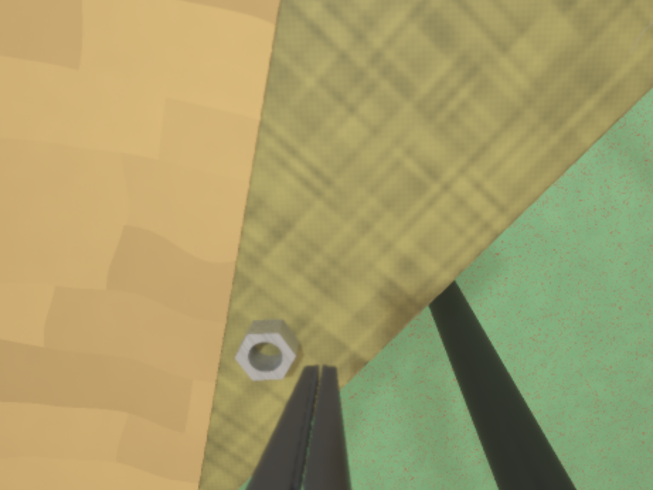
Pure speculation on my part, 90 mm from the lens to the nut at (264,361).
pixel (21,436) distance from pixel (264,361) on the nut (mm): 106
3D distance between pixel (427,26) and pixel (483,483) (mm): 1506
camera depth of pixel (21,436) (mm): 188
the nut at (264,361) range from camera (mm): 166
